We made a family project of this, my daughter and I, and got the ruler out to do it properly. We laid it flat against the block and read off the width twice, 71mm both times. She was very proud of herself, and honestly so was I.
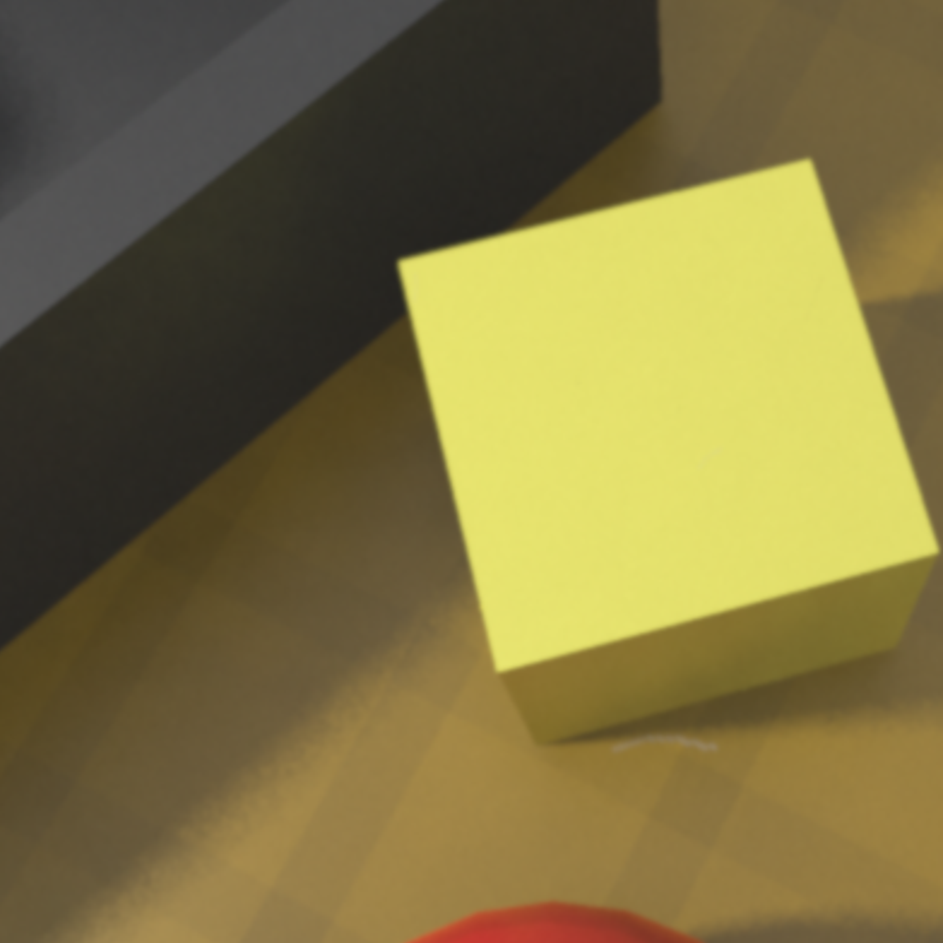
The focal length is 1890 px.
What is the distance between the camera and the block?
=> 304mm from the camera.
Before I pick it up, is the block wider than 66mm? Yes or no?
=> yes
